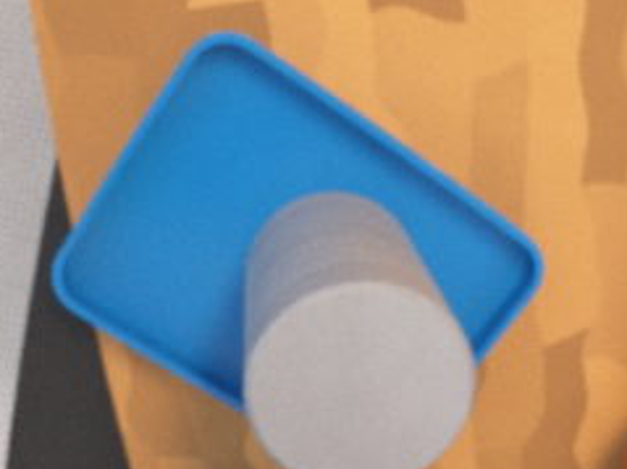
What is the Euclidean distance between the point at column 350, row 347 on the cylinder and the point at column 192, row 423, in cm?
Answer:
Around 9.8 centimeters.
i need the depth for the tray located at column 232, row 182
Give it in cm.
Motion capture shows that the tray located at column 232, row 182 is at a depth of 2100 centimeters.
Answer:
I think there's been a mix-up: it looks like 21.5 centimeters, not 2100 centimeters.
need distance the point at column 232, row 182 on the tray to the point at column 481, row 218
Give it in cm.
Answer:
About 6.5 centimeters apart.
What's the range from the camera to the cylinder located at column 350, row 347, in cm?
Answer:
The camera is 15.4 centimeters from the cylinder located at column 350, row 347.
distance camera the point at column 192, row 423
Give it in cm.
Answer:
Close to 23.7 centimeters.
